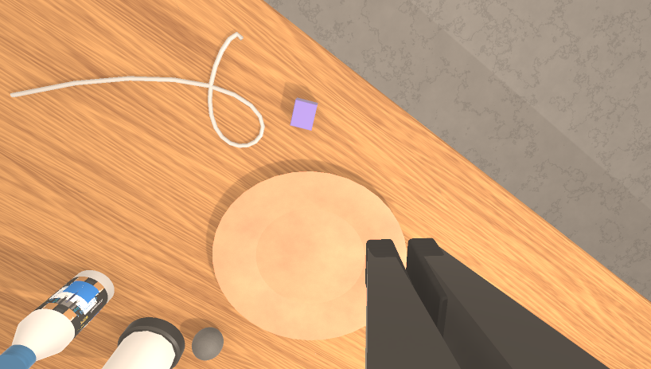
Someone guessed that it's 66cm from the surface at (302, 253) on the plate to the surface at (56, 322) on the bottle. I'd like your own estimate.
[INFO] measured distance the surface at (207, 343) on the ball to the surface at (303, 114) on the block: 34cm
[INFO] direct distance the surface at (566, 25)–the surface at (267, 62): 99cm
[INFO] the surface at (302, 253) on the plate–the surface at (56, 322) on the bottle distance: 29cm
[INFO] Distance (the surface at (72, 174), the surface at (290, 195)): 27cm
